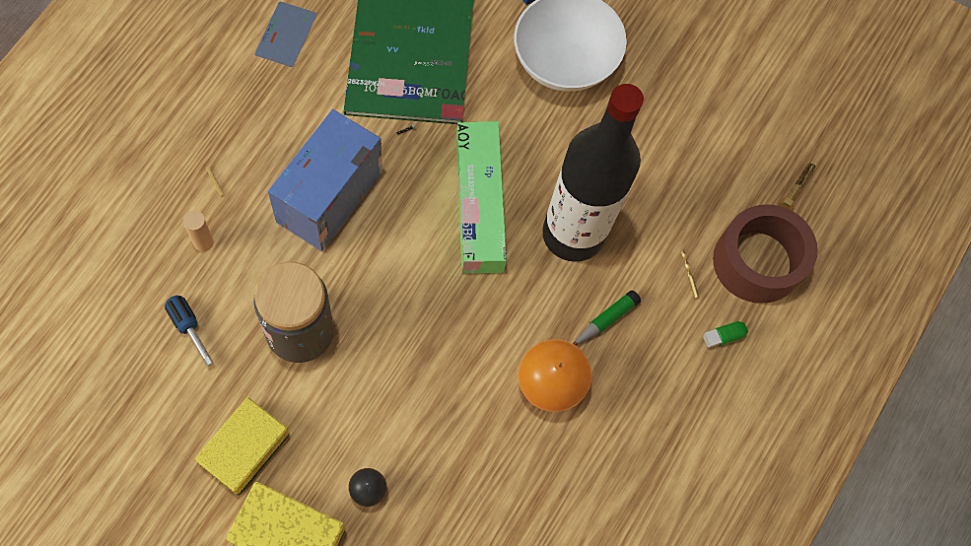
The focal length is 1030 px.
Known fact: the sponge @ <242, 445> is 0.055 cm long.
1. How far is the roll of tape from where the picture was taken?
around 121.2 cm
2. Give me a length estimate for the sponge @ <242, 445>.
It looks closer to 9 cm, so I'd double-check that 0.055 cm.
